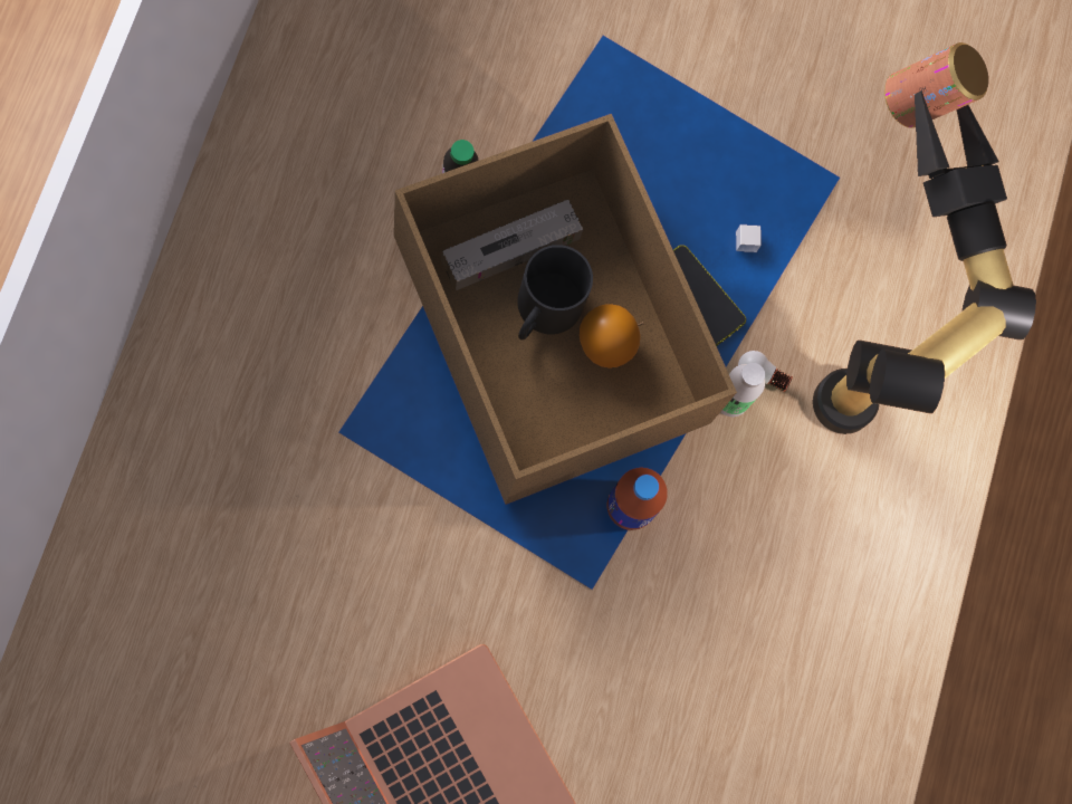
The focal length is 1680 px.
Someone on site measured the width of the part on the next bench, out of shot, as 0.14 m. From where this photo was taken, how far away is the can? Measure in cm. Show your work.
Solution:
Physical size ~ 7.1 cm
Endpoints: (924, 58), (948, 112)
Size in pixels = sqrt((948 - 924)**2 + (112 - 58)**2) = 59 px
Distance = focal length * physical size / size in pixels = 1680 * 7.1 / 59 = 202.2 cm
